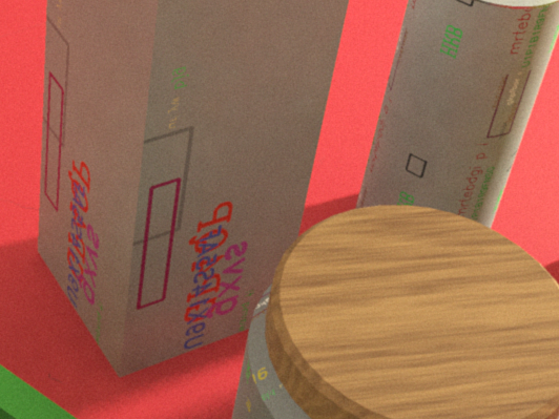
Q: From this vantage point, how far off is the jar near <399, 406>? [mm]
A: about 327 mm
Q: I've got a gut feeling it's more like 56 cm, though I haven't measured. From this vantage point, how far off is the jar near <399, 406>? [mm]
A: about 327 mm
